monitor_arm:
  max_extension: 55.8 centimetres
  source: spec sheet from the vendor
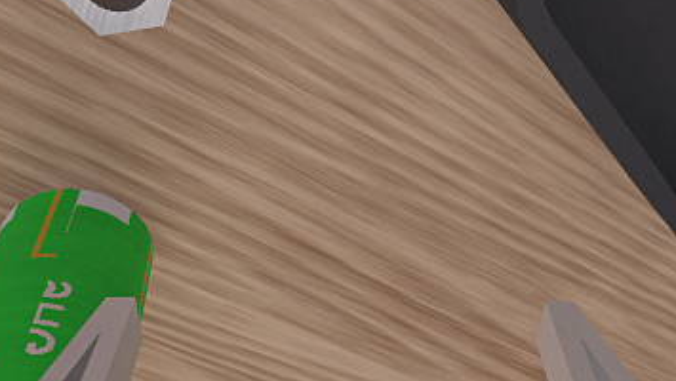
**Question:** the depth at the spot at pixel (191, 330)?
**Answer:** 29.6 centimetres.

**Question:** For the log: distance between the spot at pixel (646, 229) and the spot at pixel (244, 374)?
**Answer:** 17.7 centimetres.

